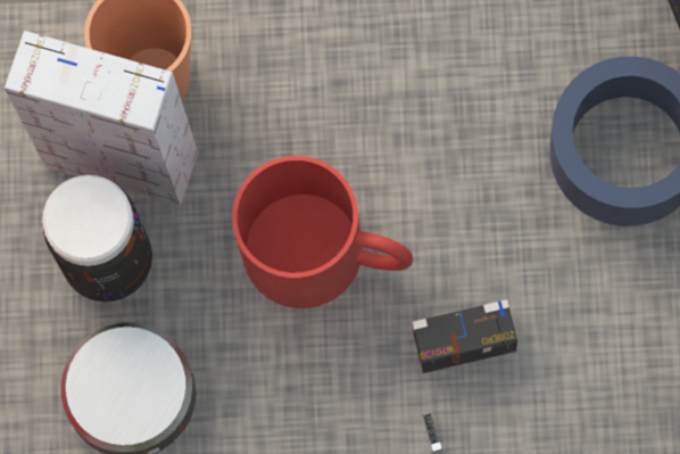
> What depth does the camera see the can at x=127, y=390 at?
Estimated at 1.82 m.
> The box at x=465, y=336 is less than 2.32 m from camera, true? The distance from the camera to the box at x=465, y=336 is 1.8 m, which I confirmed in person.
yes
